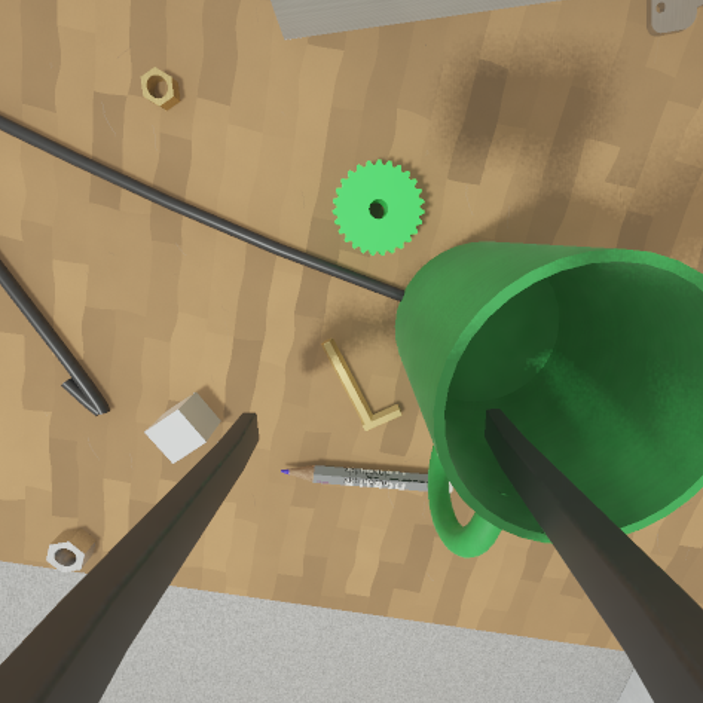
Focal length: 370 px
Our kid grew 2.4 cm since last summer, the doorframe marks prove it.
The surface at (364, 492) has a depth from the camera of 22.2 cm.
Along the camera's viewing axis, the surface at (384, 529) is 23 cm out.
